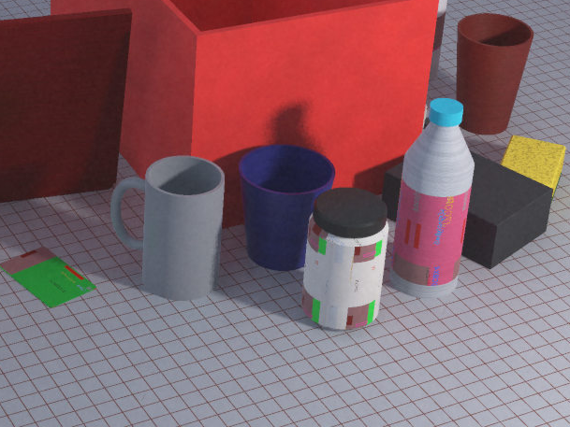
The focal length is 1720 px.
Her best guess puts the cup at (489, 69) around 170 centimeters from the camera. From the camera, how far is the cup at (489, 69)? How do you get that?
Real size ≈ 13.1 cm
Opposite edges: (493, 134), (495, 14)
Size in pixels = √((495 − 493)² + (134 − 14)²) = 120 px
Depth = focal length × real size ÷ size in pixels = 1720 × 13.1 ÷ 120 = 187.8 cm
